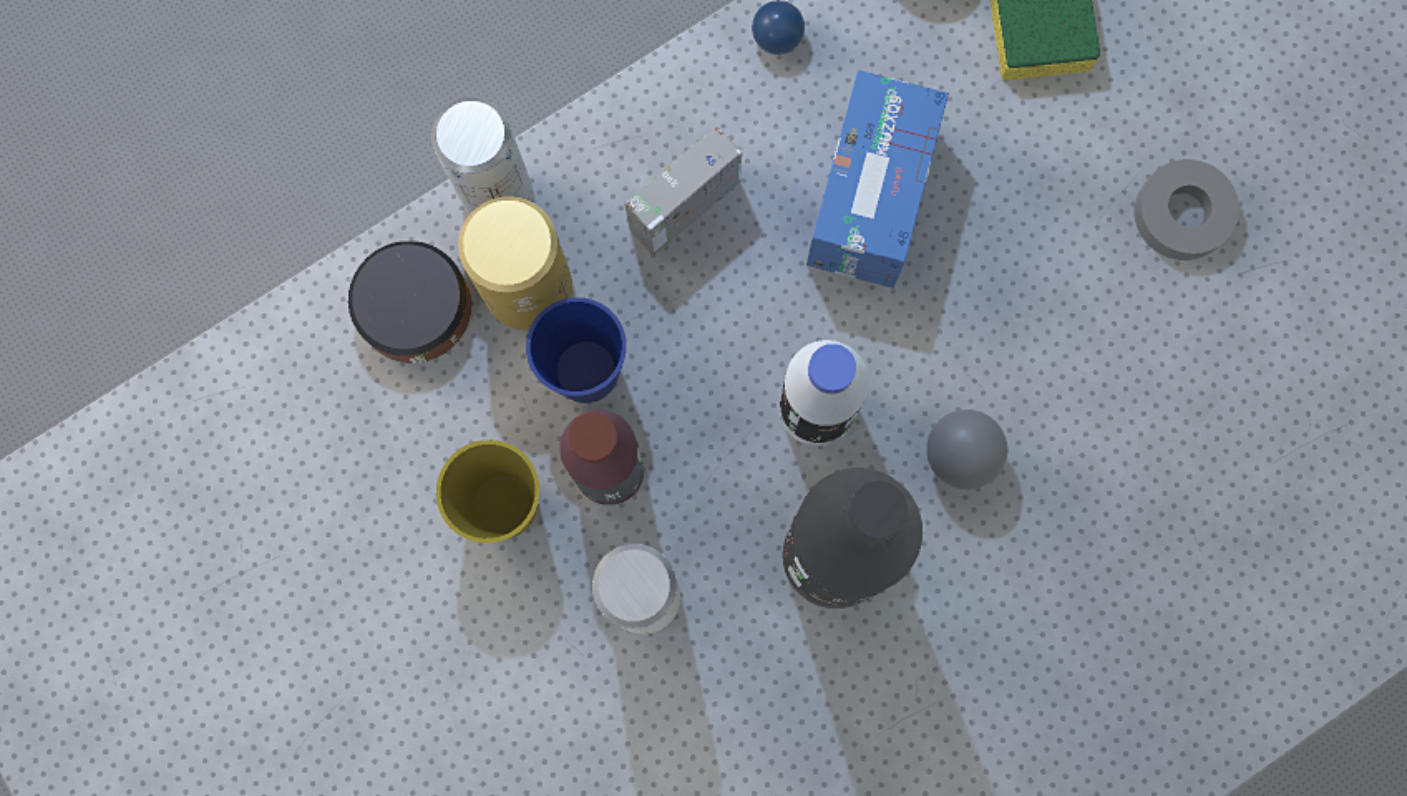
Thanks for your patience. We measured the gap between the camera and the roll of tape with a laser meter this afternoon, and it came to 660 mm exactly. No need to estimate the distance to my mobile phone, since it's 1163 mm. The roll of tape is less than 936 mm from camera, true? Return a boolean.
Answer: true
